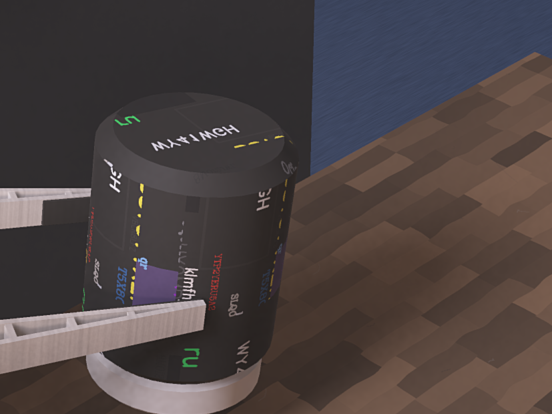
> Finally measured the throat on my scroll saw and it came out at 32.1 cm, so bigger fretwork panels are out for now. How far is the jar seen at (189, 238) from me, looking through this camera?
approximately 55.4 cm
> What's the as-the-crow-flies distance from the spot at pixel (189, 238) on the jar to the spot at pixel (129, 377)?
approximately 6.9 cm
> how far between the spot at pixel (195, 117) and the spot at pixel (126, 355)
approximately 9 cm
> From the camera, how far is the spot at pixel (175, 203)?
approximately 54.8 cm
